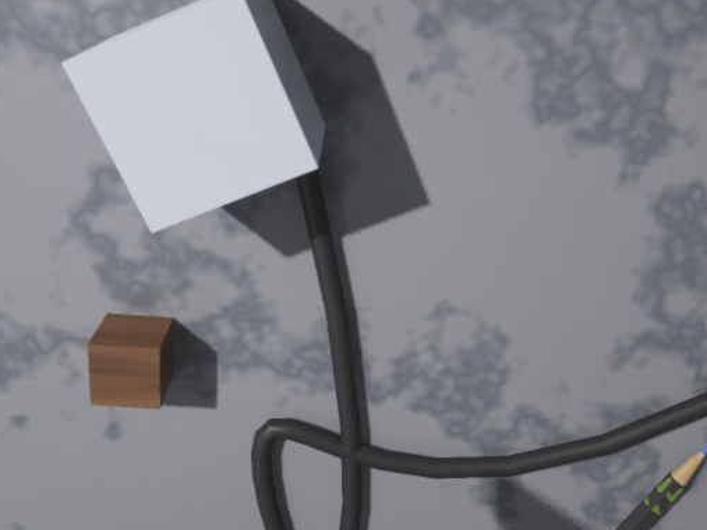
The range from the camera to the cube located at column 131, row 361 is 24.8 cm.
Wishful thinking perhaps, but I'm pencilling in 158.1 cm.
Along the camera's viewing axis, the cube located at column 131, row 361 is 24.8 cm out.
